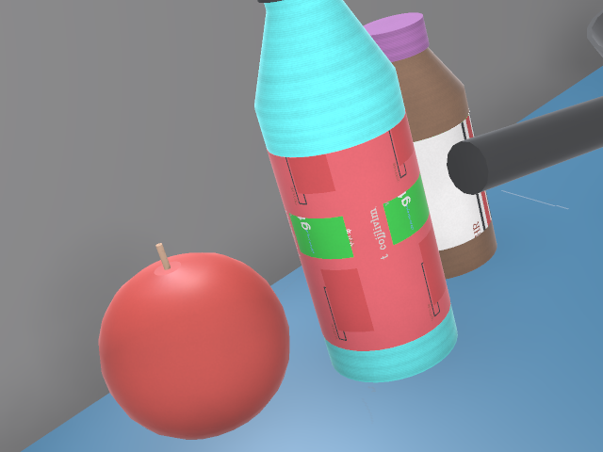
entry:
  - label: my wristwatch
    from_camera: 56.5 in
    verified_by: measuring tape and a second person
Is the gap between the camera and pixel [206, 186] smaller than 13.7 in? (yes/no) No.
